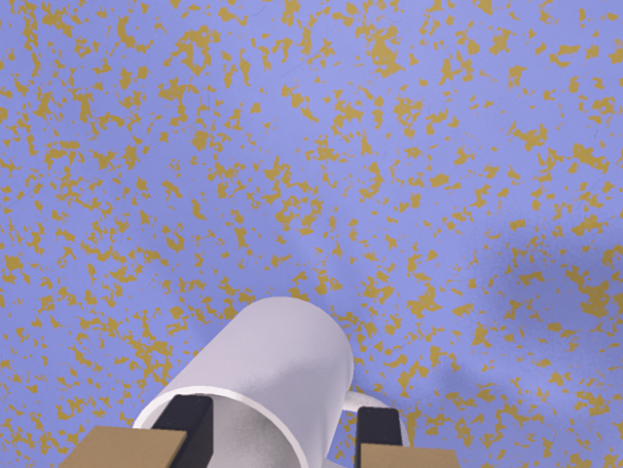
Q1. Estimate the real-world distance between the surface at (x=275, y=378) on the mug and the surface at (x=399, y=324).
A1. Roughly 0.091 metres in a straight line.

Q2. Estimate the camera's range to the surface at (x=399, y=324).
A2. About 0.279 metres from the camera.

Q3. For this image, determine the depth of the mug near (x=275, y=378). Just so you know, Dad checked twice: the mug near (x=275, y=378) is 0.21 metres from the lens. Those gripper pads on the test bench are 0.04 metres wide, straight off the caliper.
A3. 0.21 metres, as you mentioned.

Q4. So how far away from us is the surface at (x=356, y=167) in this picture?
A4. 0.258 metres from the camera.

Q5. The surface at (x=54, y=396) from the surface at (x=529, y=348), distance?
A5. It comes to 0.297 metres.

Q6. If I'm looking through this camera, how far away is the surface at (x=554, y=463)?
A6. The camera is 0.27 metres from the surface at (x=554, y=463).

